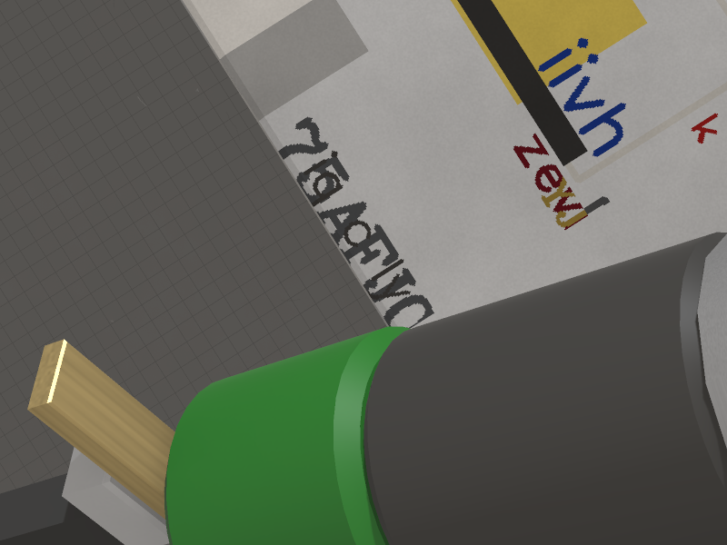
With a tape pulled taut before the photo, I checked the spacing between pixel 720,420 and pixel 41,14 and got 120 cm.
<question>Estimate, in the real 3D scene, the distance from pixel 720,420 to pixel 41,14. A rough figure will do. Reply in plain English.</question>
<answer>Straight line: 120 cm.</answer>
